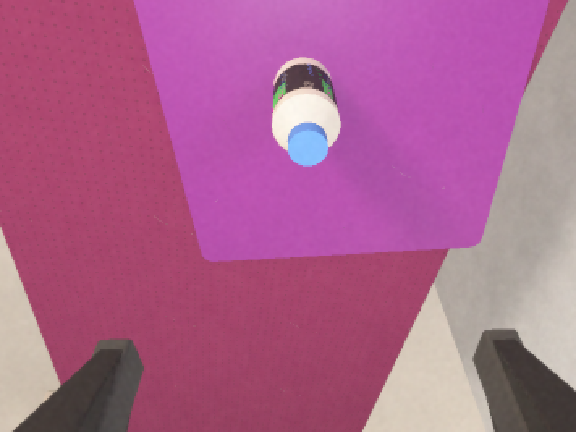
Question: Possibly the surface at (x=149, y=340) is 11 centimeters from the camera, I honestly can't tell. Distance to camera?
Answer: 66.2 centimeters.

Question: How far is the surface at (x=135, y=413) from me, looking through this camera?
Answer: 79.9 centimeters.

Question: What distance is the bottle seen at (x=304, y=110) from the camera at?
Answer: 32.6 centimeters.

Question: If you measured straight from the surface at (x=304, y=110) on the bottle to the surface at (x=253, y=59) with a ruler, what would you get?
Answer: 10.1 centimeters.

